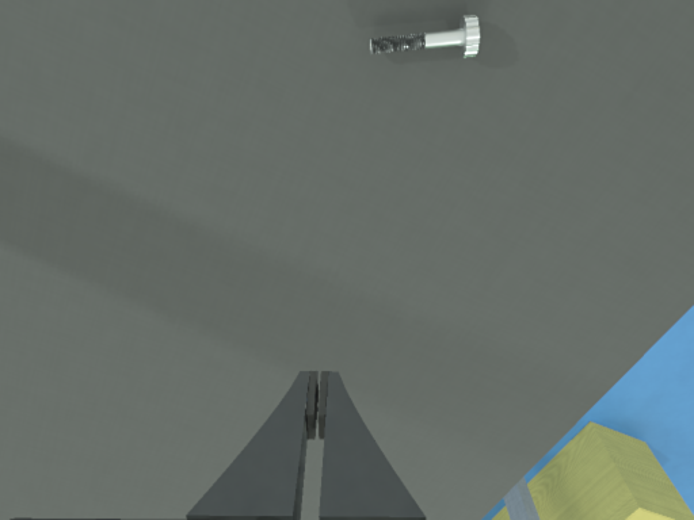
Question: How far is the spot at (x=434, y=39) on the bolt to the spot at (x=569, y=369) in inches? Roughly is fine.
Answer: 13 in

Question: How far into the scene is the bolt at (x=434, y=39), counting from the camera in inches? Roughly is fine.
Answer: 12 in

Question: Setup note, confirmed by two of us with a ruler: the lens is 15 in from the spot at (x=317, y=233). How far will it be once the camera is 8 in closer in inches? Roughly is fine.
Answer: 7 in

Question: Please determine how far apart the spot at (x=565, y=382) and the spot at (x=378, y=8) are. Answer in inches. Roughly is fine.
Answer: 14 in

